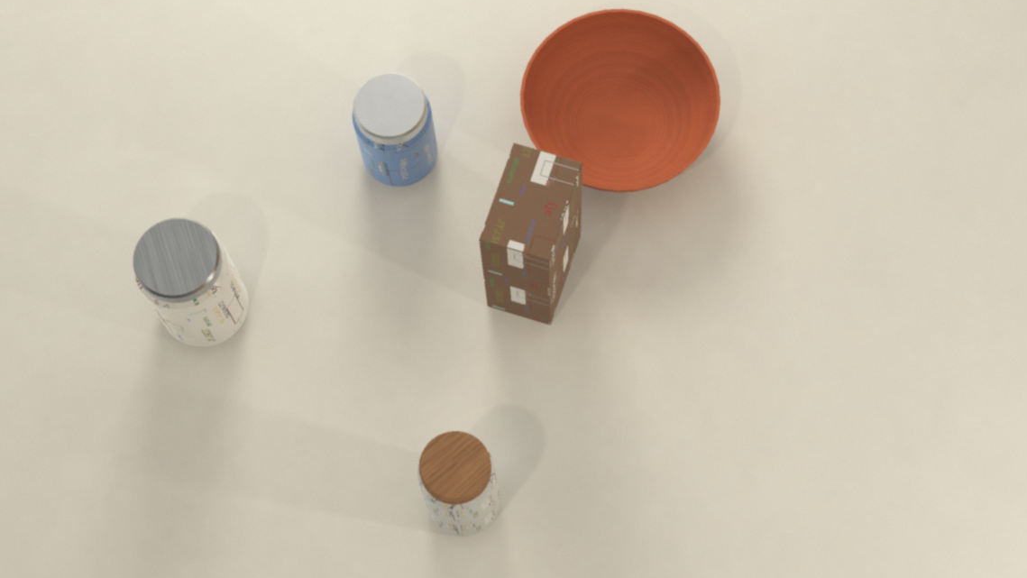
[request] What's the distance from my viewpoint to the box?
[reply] 136 centimeters
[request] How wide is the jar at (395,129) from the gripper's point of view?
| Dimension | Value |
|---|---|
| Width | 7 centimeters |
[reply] 7 centimeters
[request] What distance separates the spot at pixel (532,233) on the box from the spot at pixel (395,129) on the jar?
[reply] 19 centimeters
